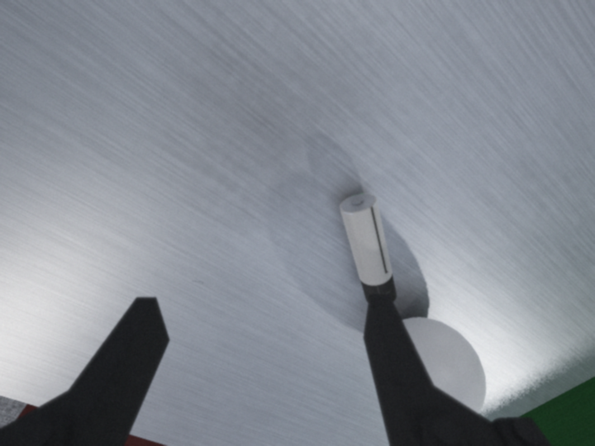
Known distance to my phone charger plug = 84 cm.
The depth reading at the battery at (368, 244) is 15.1 cm.
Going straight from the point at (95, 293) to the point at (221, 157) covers 11.8 cm.
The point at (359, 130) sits 14.1 cm from the camera.
